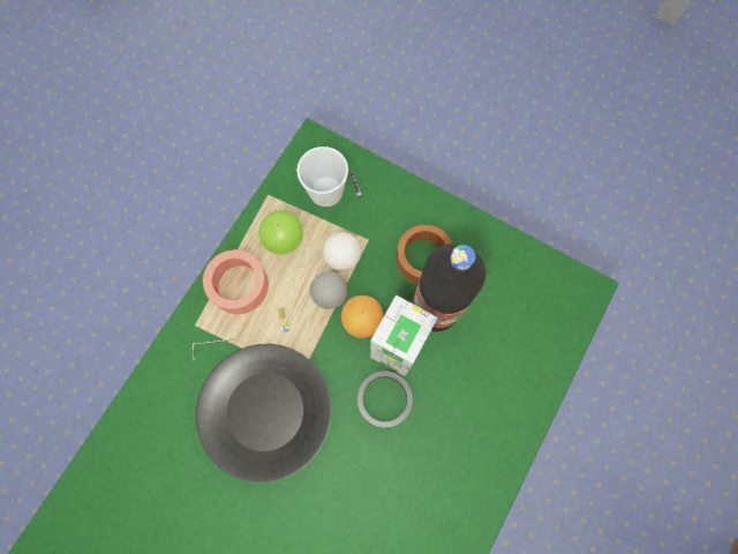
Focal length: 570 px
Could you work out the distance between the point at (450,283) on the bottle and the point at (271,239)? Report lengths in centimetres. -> 36.7 centimeters
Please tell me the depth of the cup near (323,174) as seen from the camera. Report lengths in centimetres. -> 109.6 centimeters
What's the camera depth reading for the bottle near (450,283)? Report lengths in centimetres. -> 77.9 centimeters
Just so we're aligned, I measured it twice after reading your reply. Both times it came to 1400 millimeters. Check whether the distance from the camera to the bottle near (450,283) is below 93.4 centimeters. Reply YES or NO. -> NO
